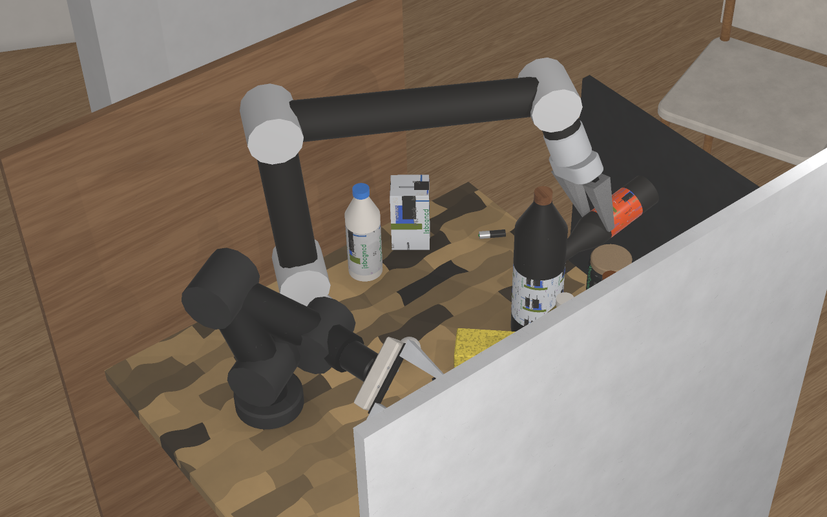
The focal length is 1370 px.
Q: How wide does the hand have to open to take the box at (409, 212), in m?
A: around 0.07 m
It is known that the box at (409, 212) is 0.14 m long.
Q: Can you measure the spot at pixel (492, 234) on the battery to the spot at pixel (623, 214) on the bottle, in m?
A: around 0.27 m
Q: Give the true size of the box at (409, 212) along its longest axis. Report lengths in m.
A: 0.14 m
